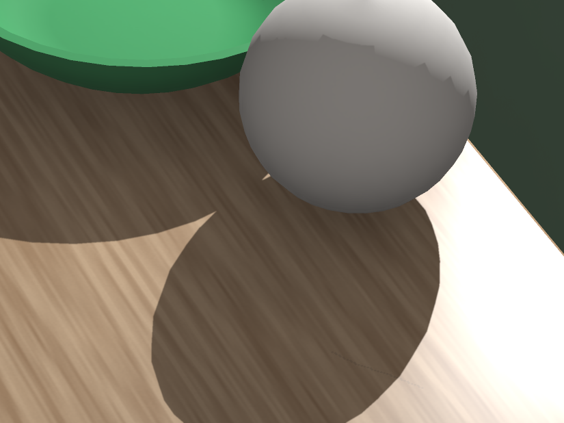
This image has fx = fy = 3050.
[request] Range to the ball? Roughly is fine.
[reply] 70 cm
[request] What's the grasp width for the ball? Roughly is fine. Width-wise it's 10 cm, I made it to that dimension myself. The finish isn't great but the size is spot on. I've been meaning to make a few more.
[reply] 10 cm
